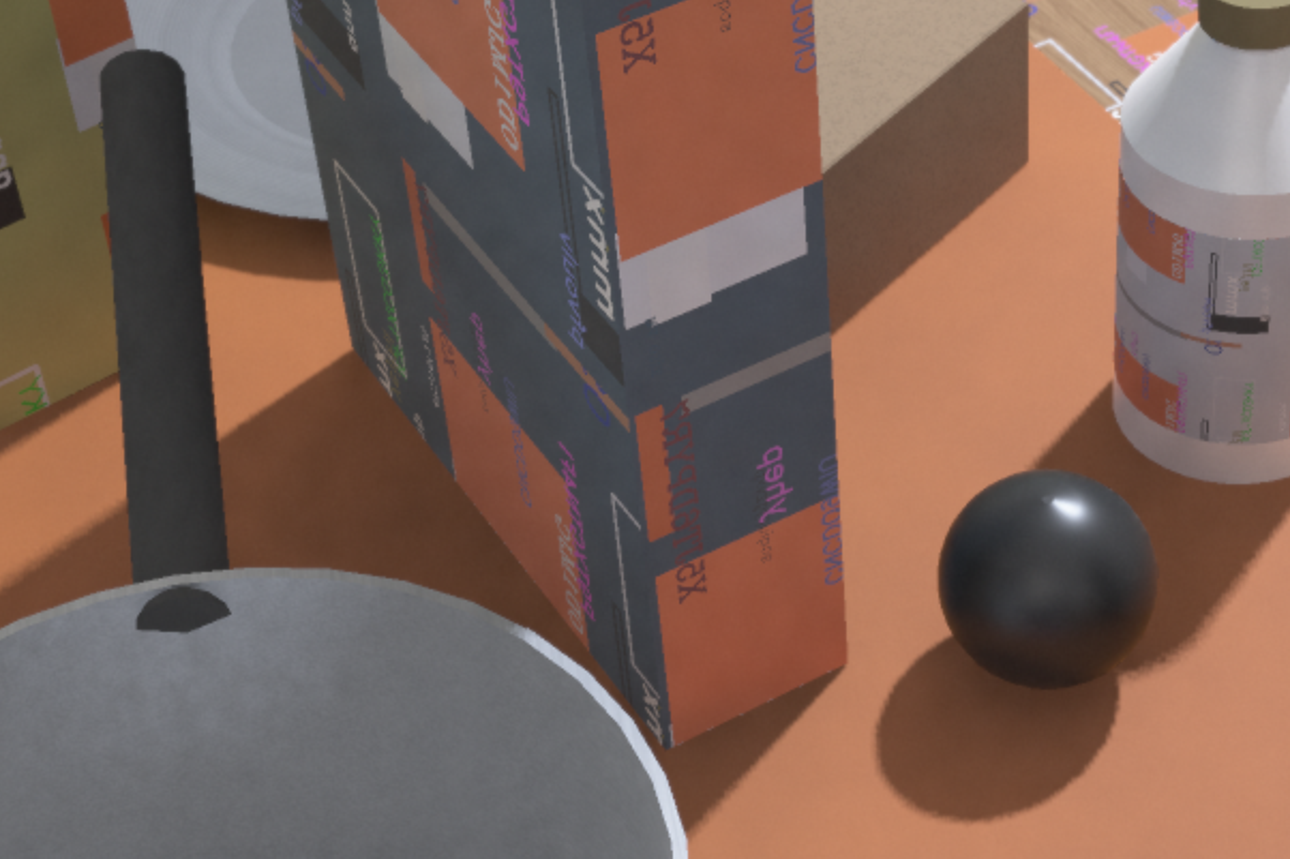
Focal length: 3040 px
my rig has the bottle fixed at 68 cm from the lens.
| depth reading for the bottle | 68 cm. |
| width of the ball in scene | 4.8 cm. |
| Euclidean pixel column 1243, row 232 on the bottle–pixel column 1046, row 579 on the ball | 9.3 cm. |
